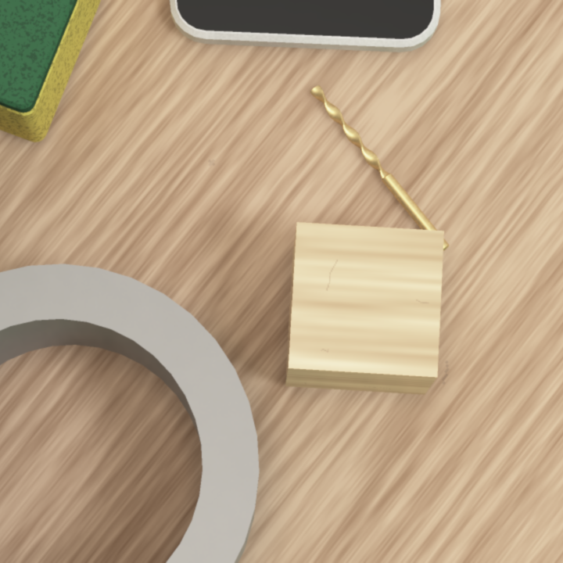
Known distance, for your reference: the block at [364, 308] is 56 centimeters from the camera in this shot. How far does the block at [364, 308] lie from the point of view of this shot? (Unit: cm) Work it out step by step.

Distance = 56.0 cm, as given
There's nothing to calculate: the depth is 56.0 cm.
